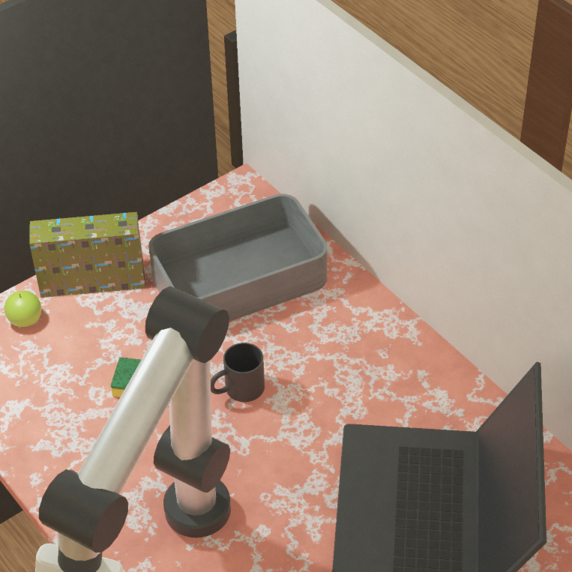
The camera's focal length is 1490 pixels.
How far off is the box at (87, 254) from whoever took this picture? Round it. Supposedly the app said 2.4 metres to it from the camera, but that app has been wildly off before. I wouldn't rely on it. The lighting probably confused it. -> 2.8 metres
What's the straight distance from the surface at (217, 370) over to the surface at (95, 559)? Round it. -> 0.7 metres
